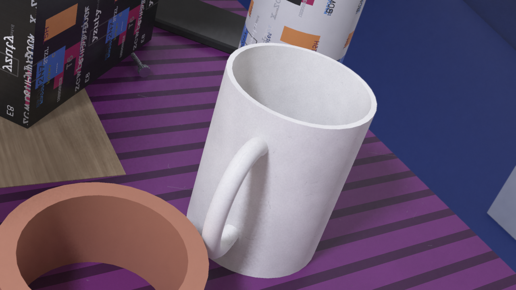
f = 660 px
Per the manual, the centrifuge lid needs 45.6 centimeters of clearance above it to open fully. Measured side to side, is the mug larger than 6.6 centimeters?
yes

